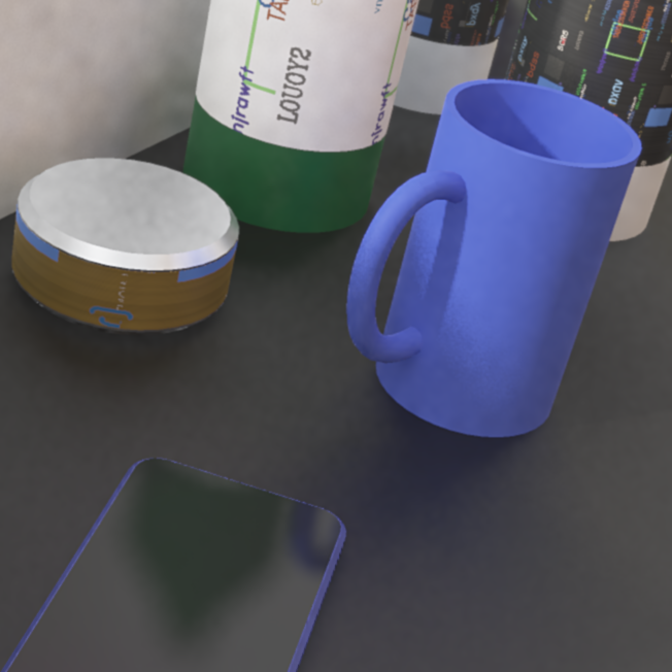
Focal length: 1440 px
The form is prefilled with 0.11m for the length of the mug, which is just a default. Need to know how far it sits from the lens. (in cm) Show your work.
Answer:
Real size ≈ 13.0 cm
Edges: (424, 418), (539, 85)
Size in pixels = √((539 - 424)² + (418 - 85)²) = 352 px
Distance from the camera = focal length × real size / size in pixels = 1440 × 13.0 / 352 = 53.2 cm
